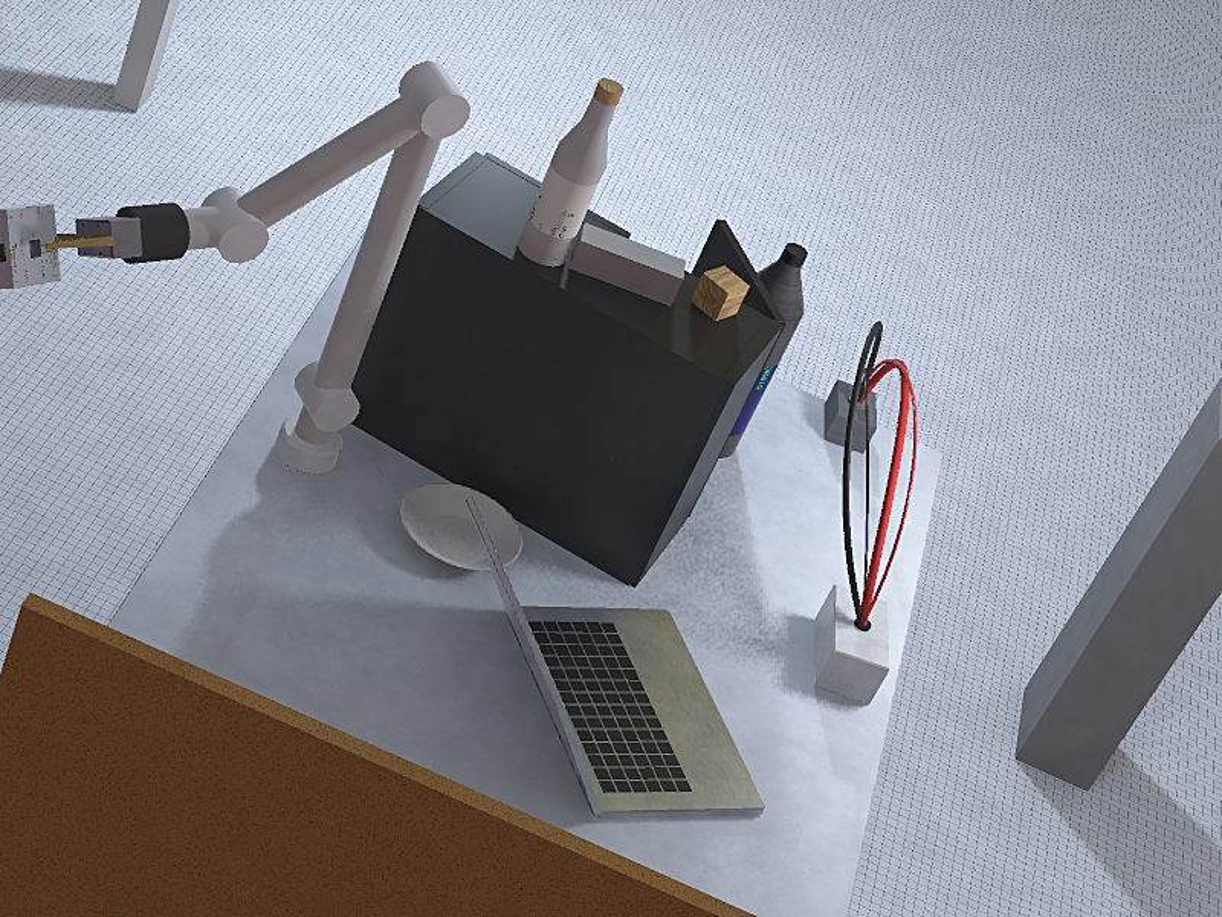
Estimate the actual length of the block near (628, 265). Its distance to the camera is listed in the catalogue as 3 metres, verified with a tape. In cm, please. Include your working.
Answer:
Distance from the camera = 300.0 cm (as stated)
Edges: (574, 244), (680, 284)
Span in pixels = sqrt((680 - 574)^2 + (284 - 244)^2) = 113 px
Focal length: about 2580 px
Real span = distance from the camera * span in pixels / focal length = 300.0 * 113 / 2580 = 13.1 cm
